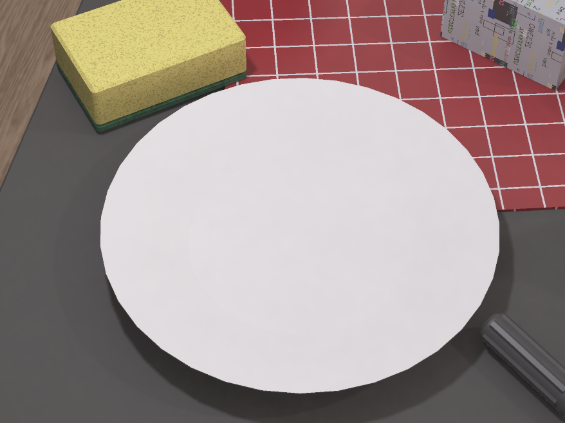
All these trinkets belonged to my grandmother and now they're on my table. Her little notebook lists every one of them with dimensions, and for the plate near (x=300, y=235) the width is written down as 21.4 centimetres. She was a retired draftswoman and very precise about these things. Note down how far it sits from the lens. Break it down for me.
Actual size ≈ 21.4 cm (from the question)
Endpoints: (100, 235), (499, 235)
Size in the image = 499 - 100 = 399 px
Focal length ≈ 1380 px
Distance = focal length × actual size / size in the image = 1380 × 21.4 / 399 = 74.0 cm
